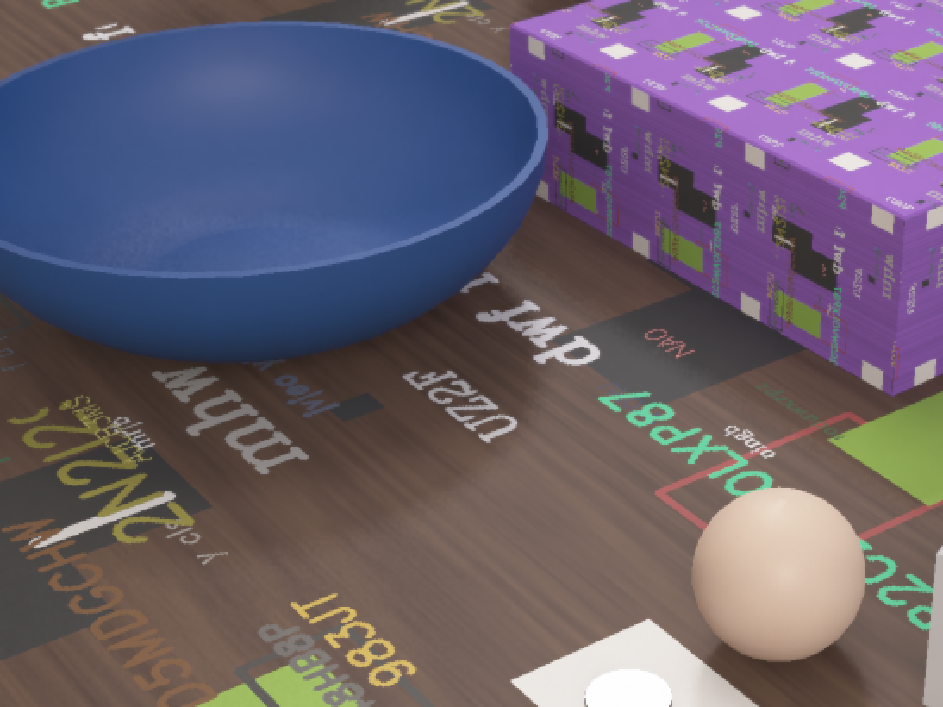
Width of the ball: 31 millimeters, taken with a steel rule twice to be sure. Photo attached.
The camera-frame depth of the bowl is 555 millimeters.
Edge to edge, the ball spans 31 millimeters.
